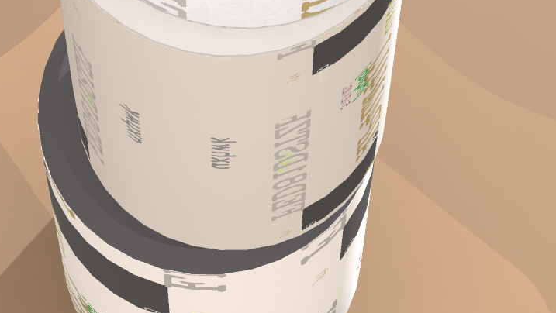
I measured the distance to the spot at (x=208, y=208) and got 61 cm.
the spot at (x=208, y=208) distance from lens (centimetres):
61
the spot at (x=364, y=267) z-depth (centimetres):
75.5
